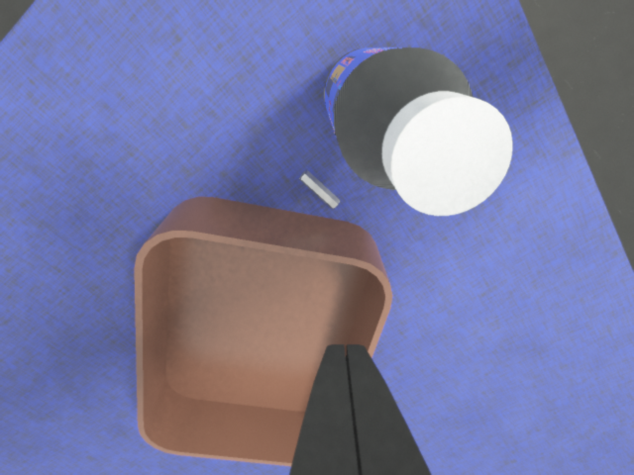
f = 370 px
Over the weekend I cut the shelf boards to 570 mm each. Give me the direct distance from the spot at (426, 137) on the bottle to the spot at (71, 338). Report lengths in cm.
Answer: The distance is about 35.5 cm.
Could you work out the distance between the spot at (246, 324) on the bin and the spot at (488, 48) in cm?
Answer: Straight line: 26.9 cm.
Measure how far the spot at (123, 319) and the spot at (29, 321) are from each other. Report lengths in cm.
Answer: Estimated: 8 cm.
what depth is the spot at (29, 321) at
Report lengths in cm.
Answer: Close to 31.2 cm.
